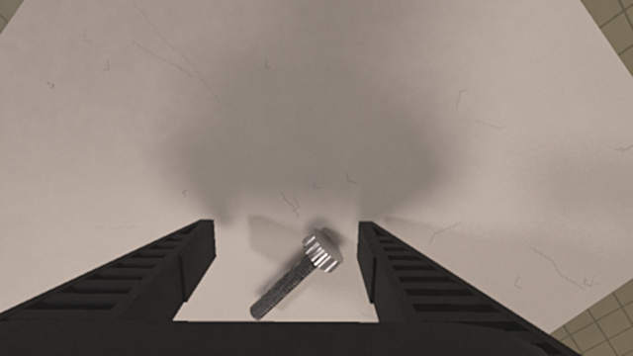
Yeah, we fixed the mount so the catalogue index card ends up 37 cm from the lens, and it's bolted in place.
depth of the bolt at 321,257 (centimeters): 12
